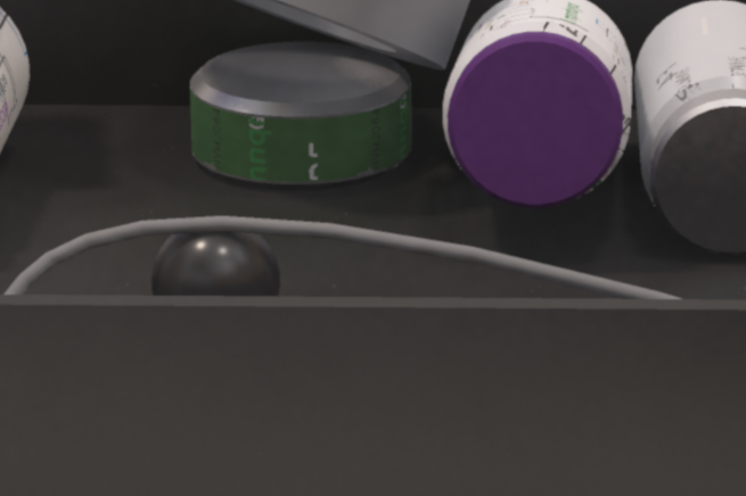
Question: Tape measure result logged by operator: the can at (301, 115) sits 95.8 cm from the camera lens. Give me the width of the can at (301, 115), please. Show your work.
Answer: Distance = 95.8 cm, as given
Edge pixels: (191, 116), (410, 116)
Size in pixels = 410 - 191 = 219 px
Focal length ≈ 3260 px
Real size = distance × size in pixels / focal length = 95.8 × 219 / 3260 = 6.4 cm
